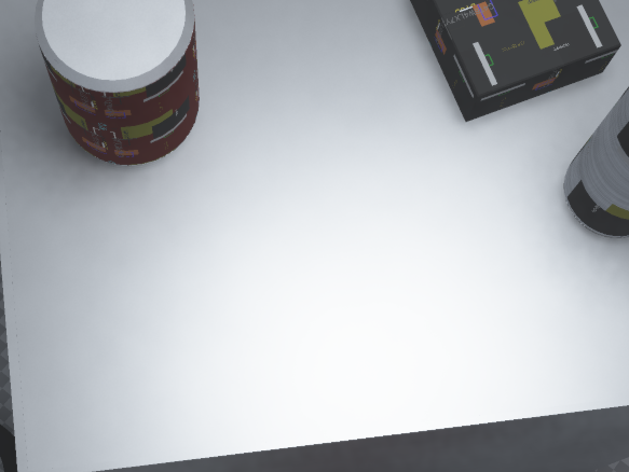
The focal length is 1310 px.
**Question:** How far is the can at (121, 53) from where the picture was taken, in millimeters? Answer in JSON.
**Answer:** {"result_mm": 593}

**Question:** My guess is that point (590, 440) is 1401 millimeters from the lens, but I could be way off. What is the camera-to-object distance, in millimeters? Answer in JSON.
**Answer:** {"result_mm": 834}

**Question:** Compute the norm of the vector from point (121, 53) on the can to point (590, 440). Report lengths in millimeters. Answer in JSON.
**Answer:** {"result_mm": 415}

